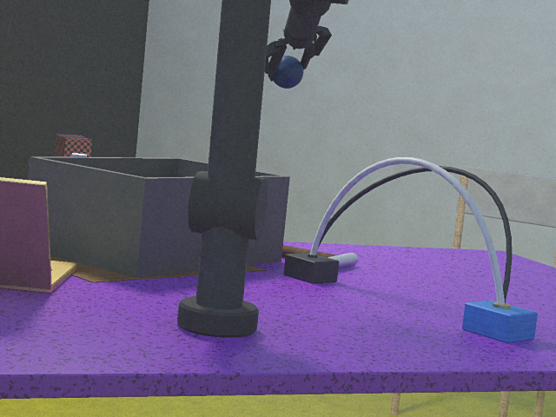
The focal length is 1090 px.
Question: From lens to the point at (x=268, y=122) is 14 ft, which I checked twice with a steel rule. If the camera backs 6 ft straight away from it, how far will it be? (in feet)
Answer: 20 ft

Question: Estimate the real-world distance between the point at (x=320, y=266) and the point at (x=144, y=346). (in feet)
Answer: 1.5 ft

